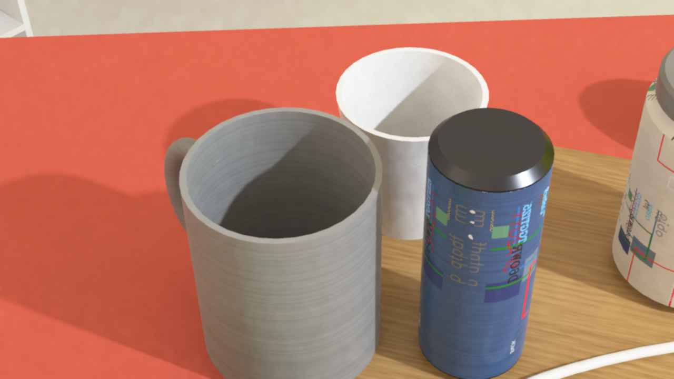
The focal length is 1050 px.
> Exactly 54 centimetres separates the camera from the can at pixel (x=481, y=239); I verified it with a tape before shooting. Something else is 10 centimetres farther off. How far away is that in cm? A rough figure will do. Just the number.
64
